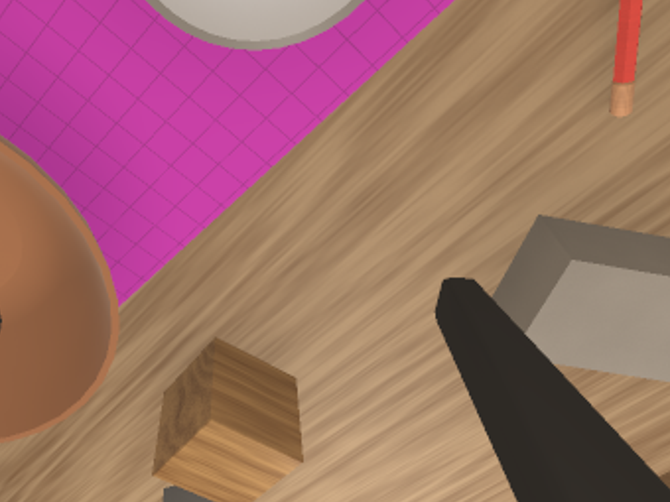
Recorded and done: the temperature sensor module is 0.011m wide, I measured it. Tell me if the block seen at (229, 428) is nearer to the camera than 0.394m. Yes.
